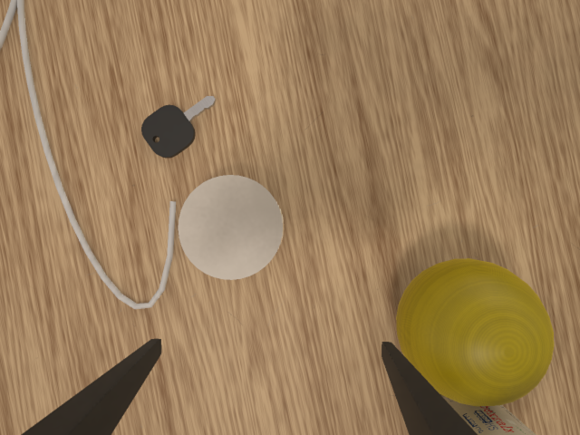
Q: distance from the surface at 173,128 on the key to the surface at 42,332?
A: about 14cm
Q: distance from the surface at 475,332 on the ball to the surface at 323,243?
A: about 9cm
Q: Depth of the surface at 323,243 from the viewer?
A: about 21.3cm
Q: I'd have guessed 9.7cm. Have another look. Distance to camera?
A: about 21.3cm
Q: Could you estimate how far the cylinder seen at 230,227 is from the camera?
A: about 19cm
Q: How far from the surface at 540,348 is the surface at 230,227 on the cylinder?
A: about 14.5cm
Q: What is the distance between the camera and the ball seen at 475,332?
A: about 14.7cm
